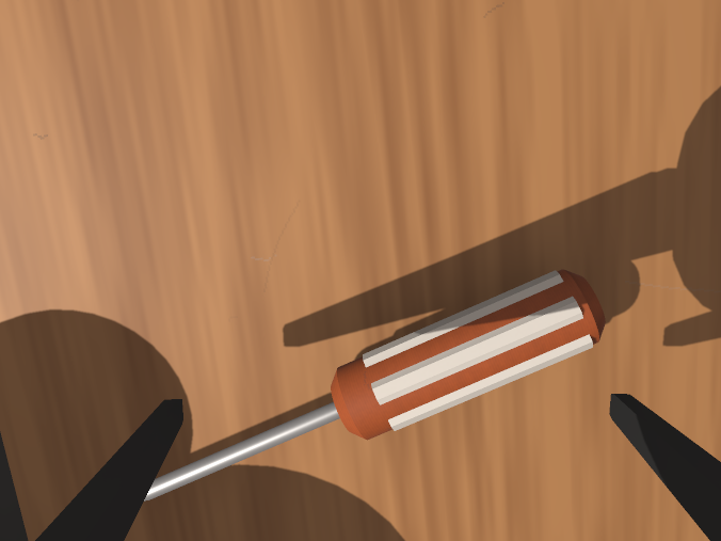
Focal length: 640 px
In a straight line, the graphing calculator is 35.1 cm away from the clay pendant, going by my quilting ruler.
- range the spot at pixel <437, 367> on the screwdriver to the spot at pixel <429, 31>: 7.3 cm
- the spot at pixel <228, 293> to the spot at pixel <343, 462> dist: 5.3 cm
